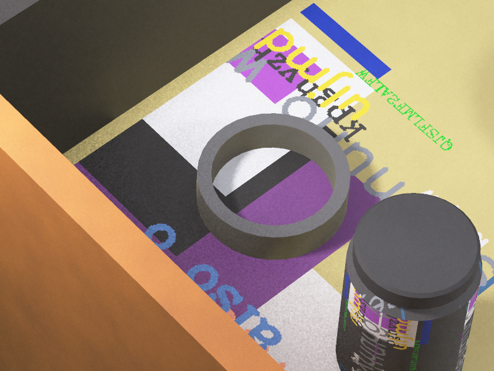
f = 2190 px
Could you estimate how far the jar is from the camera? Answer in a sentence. The depth is 1174mm.
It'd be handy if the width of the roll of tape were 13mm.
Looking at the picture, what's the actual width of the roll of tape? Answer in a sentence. That'd be about 92mm.
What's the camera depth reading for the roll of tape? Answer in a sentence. It's roughly 1366mm from the lens.
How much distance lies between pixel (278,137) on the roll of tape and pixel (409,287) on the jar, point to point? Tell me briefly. Just about 220mm.
